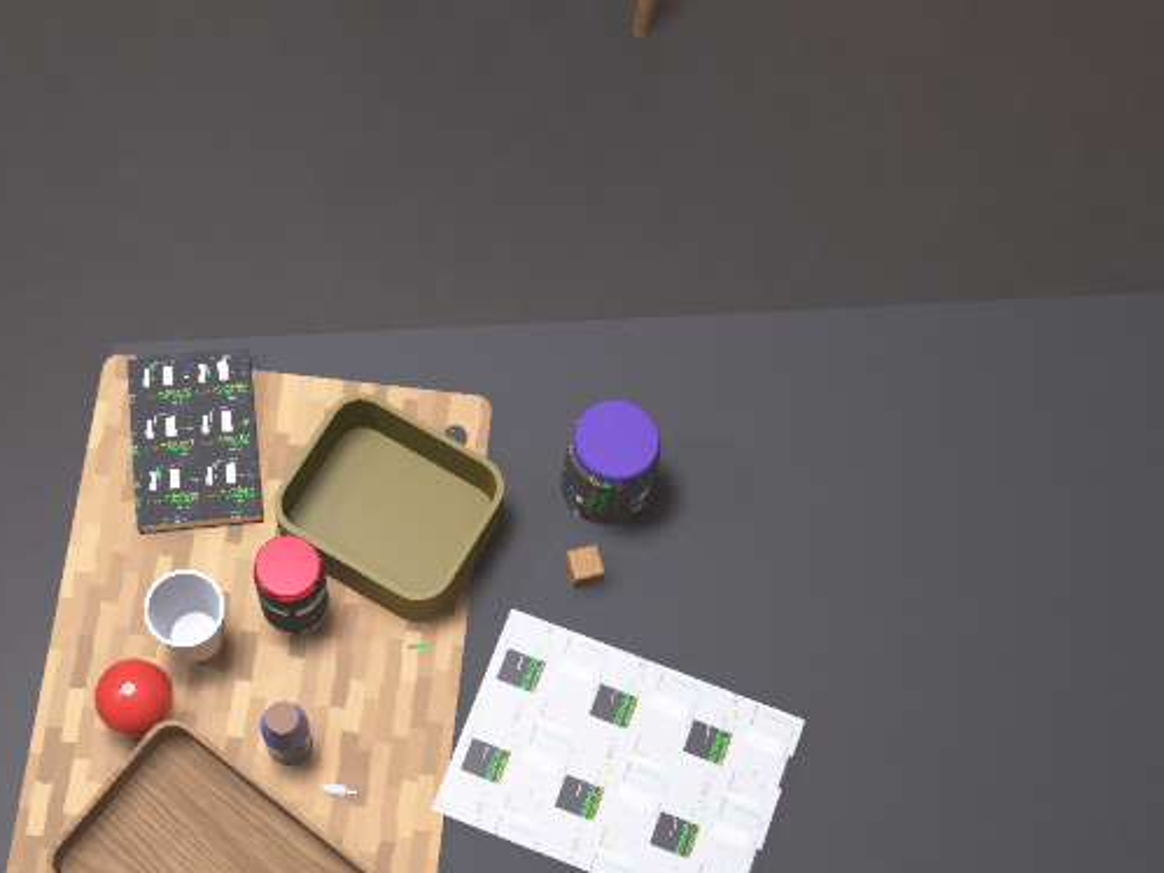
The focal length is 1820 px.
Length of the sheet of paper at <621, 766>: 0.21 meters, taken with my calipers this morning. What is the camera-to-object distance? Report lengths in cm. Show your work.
True size = 21.0 cm (given)
Edges: (472, 710), (768, 824)
Size in the image = √((768 - 472)² + (824 - 710)²) = 317 px
Depth = focal length × true size / size in the image = 1820 × 21.0 / 317 = 120.6 cm
